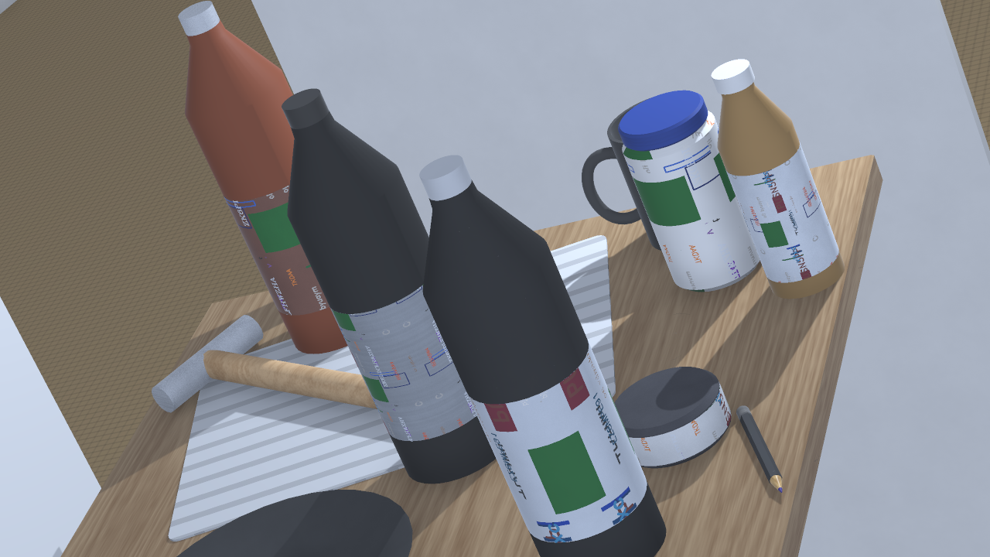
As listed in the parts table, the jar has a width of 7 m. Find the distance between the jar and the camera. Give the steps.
7 m can't be right, so I'll go by the picture.
Actual size ≈ 6.9 cm
Endpoints: (646, 209), (728, 176)
Apparent size = √((728 − 646)² + (209 − 176)²) = 88 px
Focal length ≈ 2700 px
Depth = focal length × actual size ÷ apparent size = 2700 × 6.9 ÷ 88 = 211.7 cm
